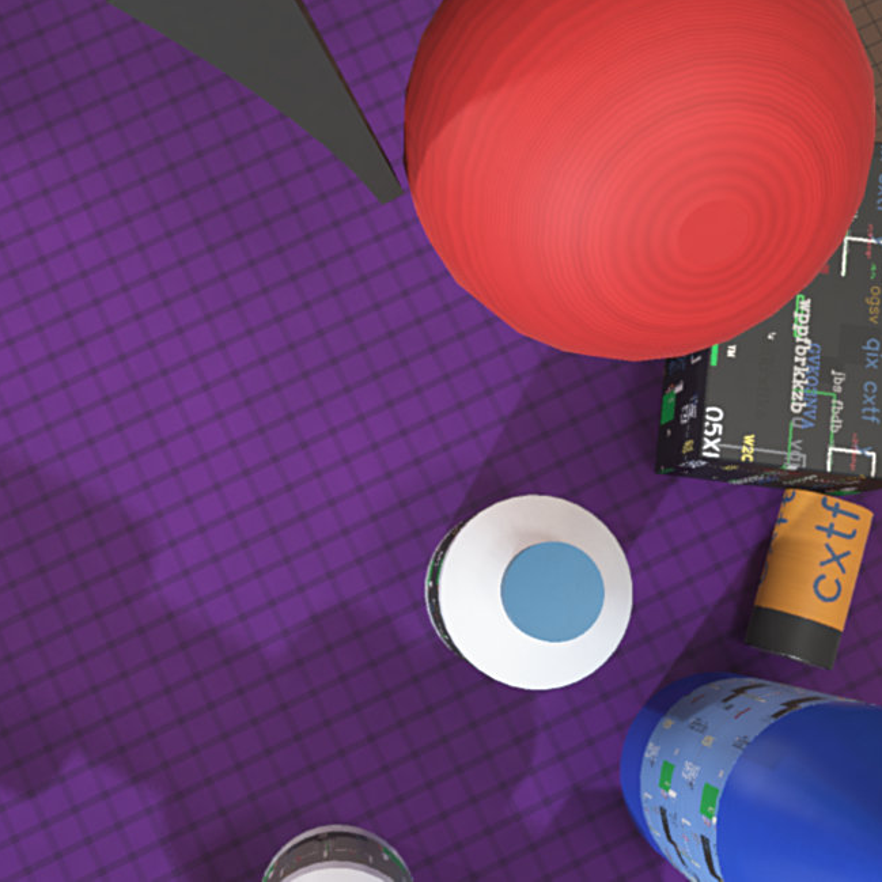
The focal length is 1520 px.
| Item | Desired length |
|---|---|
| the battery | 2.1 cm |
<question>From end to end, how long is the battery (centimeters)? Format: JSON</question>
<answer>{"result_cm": 6.2}</answer>
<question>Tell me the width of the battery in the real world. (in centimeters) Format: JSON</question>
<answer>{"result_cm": 3.2}</answer>
